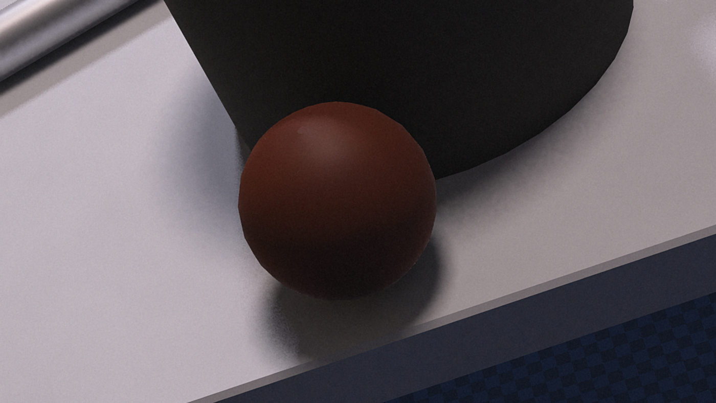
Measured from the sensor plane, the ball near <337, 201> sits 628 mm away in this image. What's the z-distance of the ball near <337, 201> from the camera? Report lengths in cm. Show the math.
Depth ≈ 62.8 cm (your figure)
There's nothing to calculate: the depth is 62.8 cm.
